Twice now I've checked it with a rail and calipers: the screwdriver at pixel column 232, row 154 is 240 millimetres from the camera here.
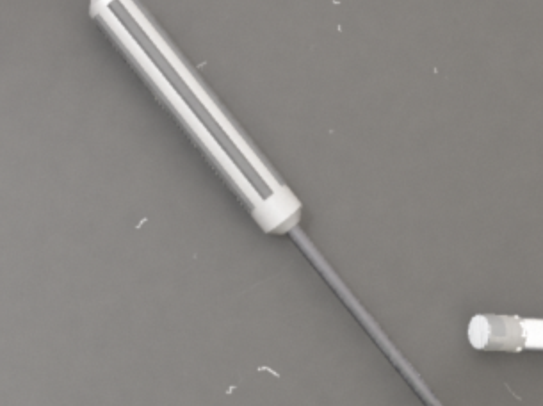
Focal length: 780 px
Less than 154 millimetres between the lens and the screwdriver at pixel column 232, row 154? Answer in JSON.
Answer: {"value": false}
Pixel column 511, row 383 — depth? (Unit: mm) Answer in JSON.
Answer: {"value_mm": 277}
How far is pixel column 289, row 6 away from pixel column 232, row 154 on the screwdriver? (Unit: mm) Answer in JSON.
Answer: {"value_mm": 73}
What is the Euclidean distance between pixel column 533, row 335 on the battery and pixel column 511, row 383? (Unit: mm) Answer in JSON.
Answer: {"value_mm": 20}
